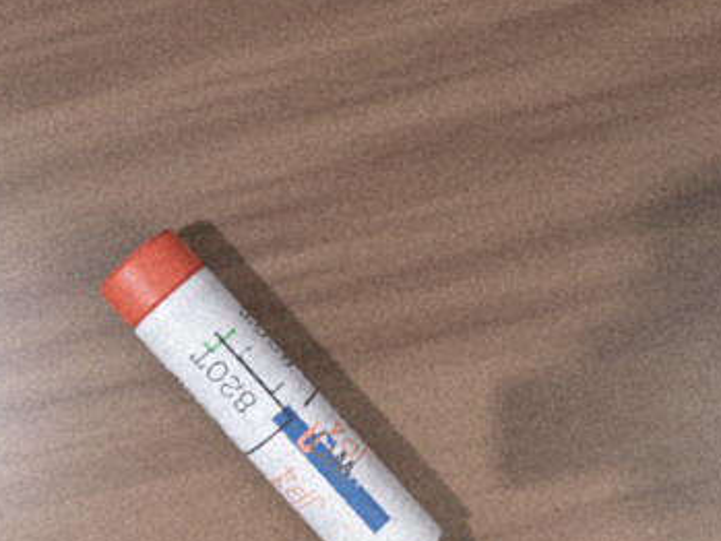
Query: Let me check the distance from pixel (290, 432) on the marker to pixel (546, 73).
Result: ~3.4 inches
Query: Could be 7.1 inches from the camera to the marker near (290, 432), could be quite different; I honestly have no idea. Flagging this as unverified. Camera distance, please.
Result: ~7.6 inches
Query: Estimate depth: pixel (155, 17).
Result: ~8.2 inches
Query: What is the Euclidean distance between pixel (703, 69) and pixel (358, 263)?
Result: ~3 inches
